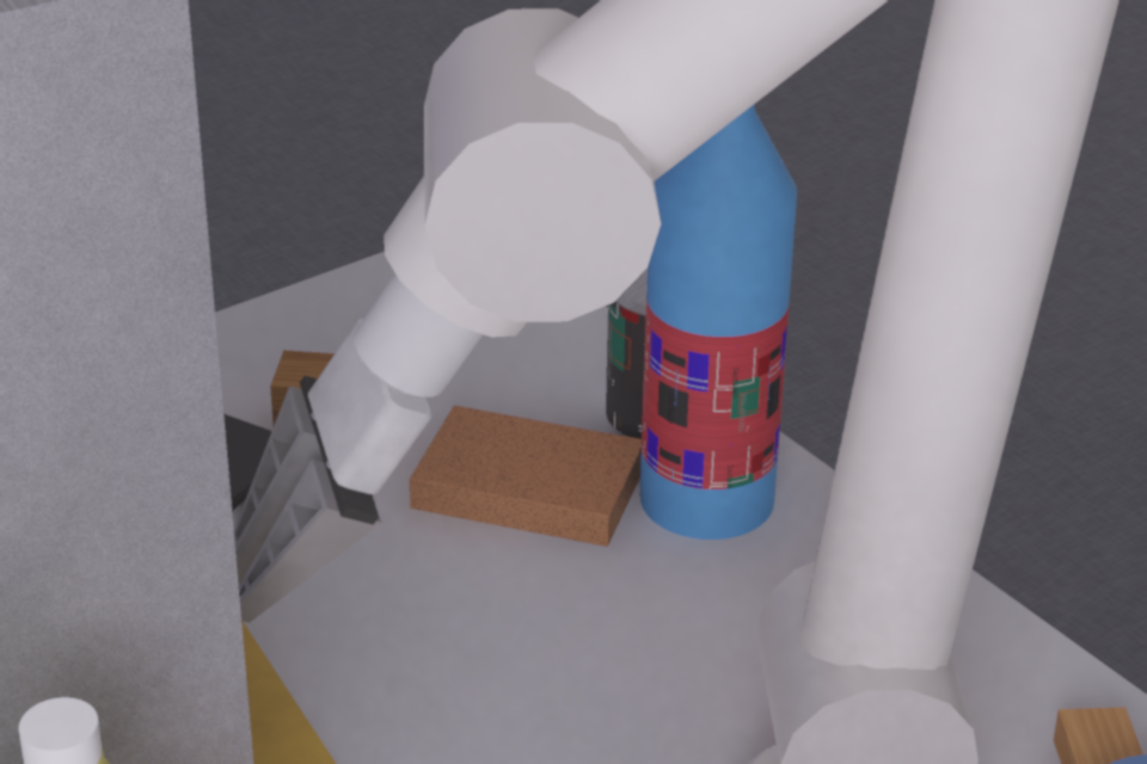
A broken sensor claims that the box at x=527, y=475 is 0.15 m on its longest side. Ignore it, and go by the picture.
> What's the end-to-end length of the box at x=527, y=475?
Roughly 0.14 m.
